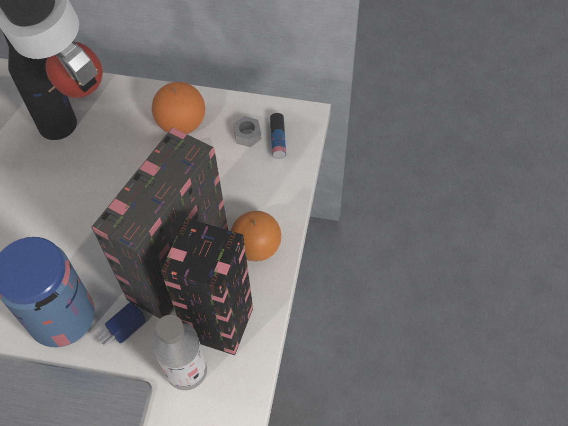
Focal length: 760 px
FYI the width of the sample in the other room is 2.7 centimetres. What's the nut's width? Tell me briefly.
3.8 centimetres

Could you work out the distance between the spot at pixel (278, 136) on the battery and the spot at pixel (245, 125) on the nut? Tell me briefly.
~5.8 centimetres

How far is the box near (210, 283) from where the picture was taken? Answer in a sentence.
Its depth is about 79.8 centimetres.

